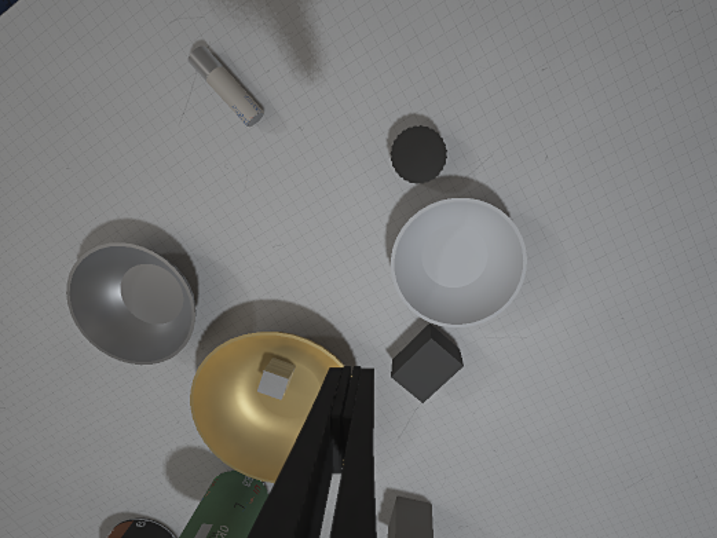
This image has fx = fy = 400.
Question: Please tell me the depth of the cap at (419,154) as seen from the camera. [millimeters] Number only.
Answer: 314

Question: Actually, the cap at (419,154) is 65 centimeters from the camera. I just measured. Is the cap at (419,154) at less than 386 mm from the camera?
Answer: no

